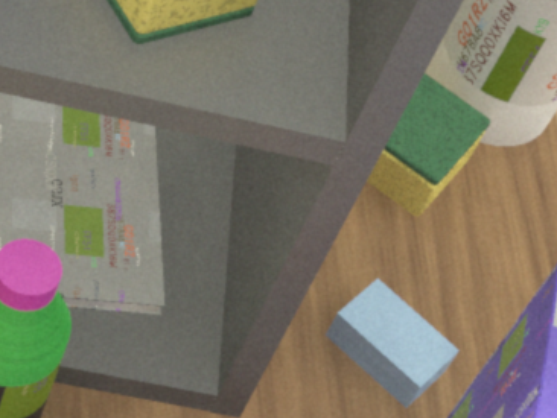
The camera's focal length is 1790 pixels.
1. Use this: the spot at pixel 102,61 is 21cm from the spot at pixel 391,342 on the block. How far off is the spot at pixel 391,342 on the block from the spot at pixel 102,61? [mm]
The answer is 210 millimeters.
